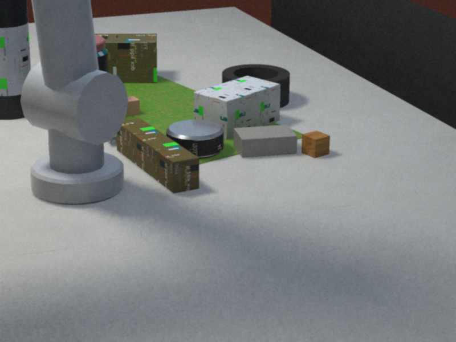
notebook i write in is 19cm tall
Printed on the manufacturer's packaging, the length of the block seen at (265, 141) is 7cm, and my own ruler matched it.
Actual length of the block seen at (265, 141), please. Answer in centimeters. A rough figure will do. 7cm
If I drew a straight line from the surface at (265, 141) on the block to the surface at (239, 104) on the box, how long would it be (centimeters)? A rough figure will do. Approximately 8cm
